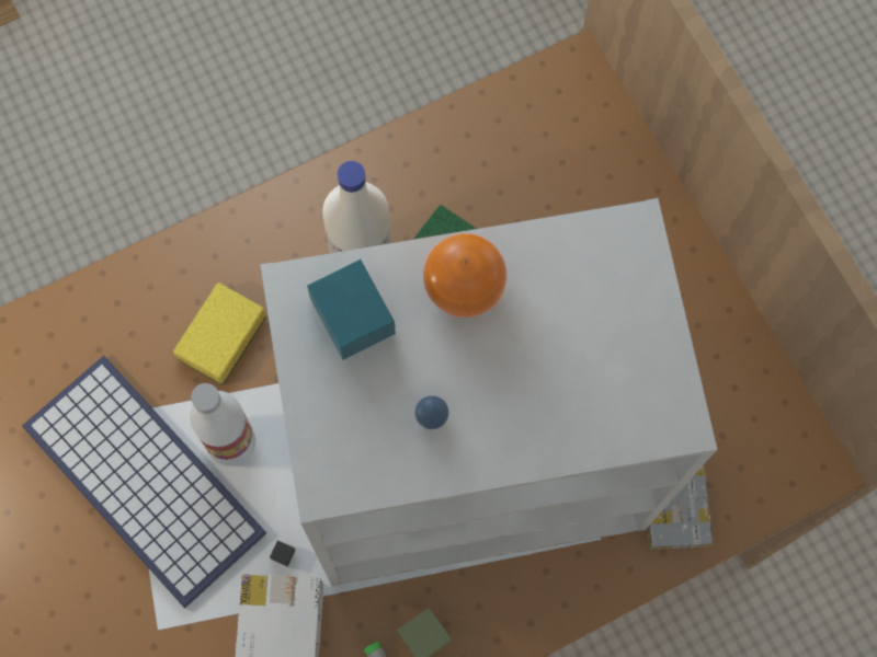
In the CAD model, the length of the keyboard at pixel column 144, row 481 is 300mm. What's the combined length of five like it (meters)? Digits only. 1.5
